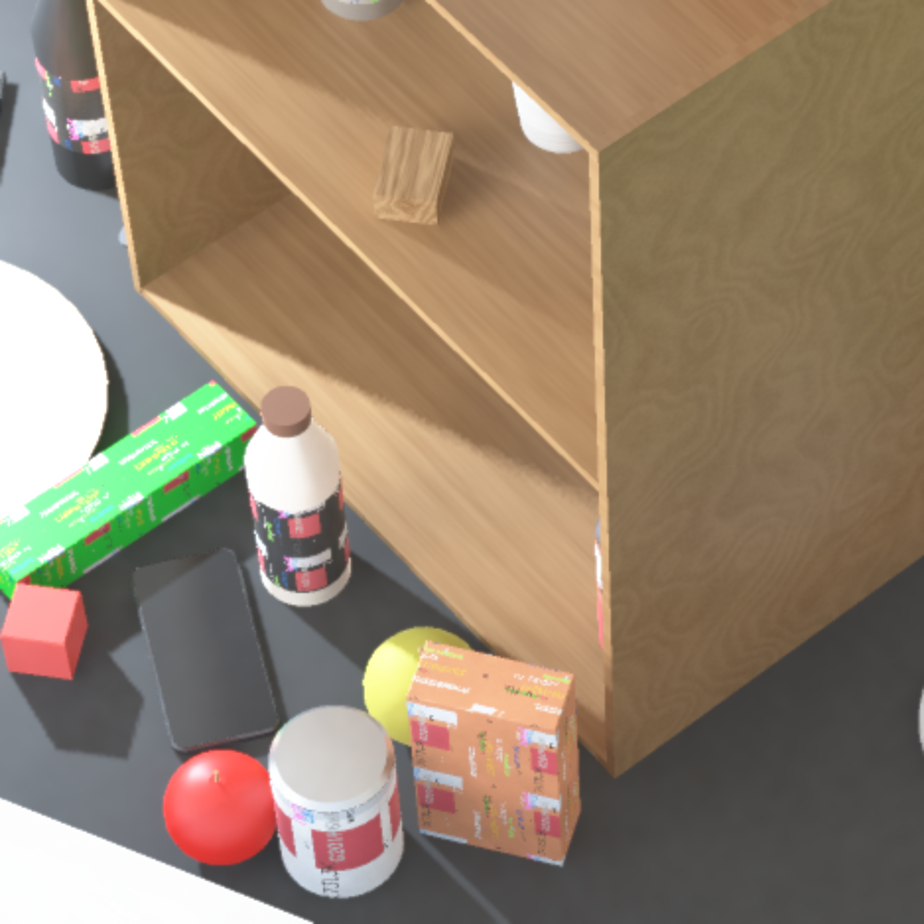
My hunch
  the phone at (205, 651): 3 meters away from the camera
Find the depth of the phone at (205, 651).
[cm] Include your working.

Actual size: about 6.7 cm
Endpoints: (152, 664), (258, 638)
Apparent size = sqrt((258 - 152)^2 + (664 - 638)^2) = 109 px
Focal length: about 4420 px
Distance from the camera = focal length * actual size / apparent size = 4420 * 6.7 / 109 = 271.7 cm
